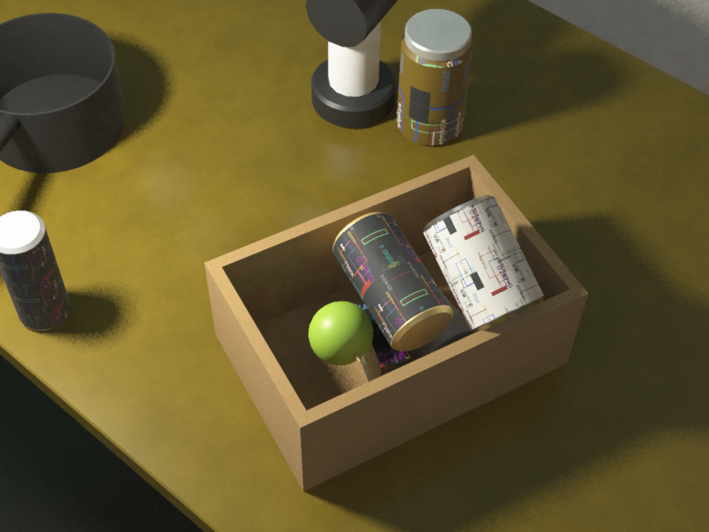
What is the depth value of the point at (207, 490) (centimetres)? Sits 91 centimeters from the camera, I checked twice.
No need to estimate: it's 91 centimeters.
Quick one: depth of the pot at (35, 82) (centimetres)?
Depth: 120.1 centimeters.
